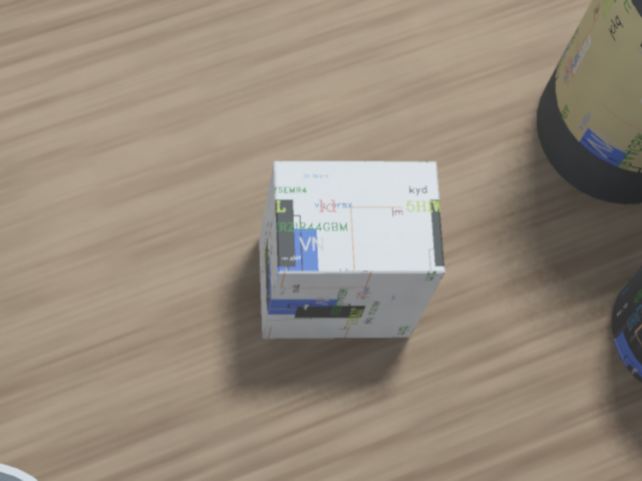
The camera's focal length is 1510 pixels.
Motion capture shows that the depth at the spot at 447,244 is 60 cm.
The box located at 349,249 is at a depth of 51.4 cm.
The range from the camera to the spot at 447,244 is 60 cm.
